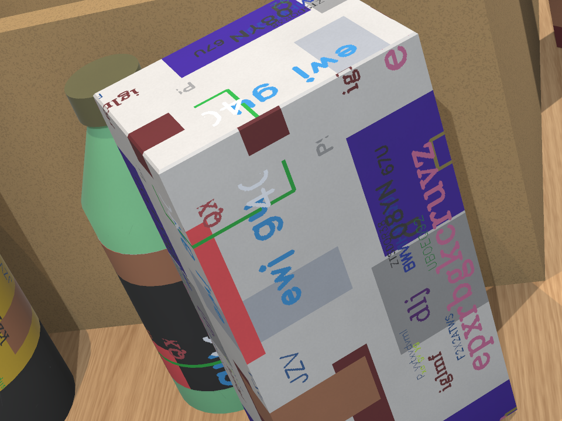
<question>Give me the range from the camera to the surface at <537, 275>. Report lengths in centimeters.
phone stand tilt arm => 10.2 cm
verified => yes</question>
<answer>About 48.4 cm.</answer>
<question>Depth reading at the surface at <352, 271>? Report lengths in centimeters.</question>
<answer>About 36.3 cm.</answer>
